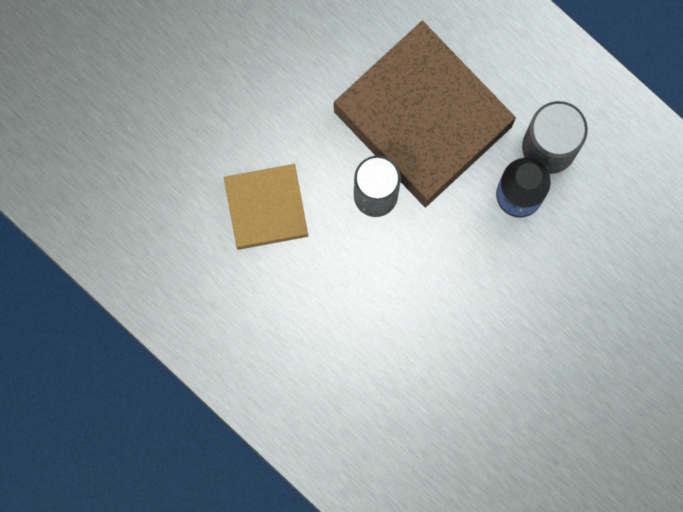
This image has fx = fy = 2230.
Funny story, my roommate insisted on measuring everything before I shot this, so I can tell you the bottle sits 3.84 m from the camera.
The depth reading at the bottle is 3.84 m.
